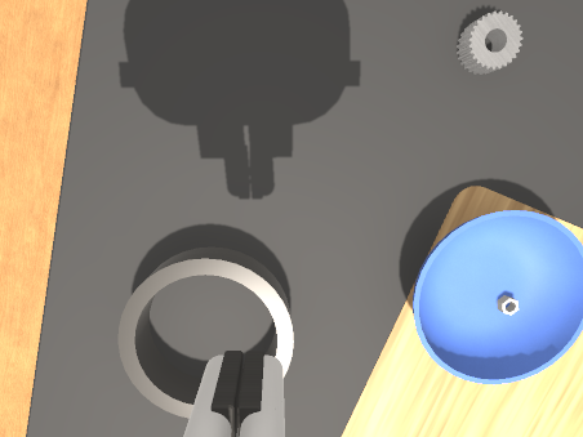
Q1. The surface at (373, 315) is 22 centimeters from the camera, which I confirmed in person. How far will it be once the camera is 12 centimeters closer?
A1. 10 centimeters

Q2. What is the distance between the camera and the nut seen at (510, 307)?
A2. approximately 21.9 centimeters

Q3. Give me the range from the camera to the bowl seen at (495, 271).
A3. approximately 21.6 centimeters

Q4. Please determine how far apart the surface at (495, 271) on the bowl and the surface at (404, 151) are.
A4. approximately 9.1 centimeters

